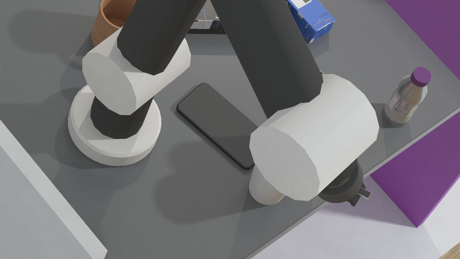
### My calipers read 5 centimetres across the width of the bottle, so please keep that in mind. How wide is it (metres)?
0.05 m

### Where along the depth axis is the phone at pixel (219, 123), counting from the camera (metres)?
Approximately 2.65 m

